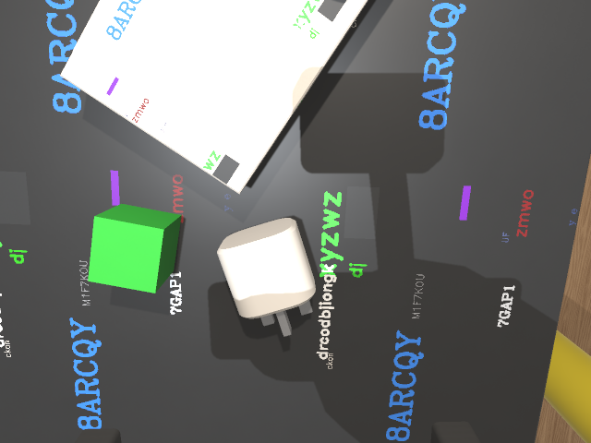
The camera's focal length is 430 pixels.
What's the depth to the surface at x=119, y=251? Somewhere near 21 cm.
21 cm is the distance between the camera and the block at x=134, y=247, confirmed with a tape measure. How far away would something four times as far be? That would be 84 cm.
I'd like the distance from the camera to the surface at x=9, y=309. 25 cm from the camera.
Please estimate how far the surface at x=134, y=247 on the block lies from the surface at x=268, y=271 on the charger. Straight line: 7 cm.
